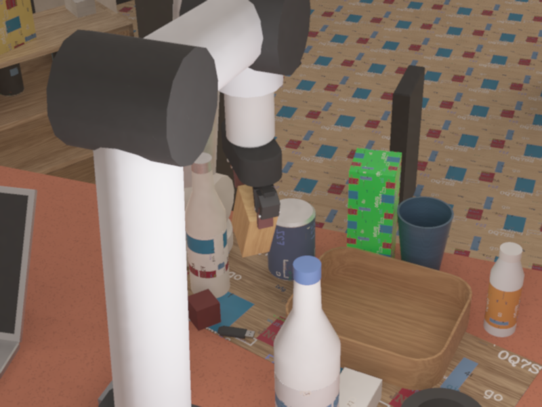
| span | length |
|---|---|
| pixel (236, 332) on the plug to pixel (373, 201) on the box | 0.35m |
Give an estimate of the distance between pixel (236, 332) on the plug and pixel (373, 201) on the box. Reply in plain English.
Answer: Straight-line distance, pixel (236, 332) on the plug to pixel (373, 201) on the box: 0.35m.
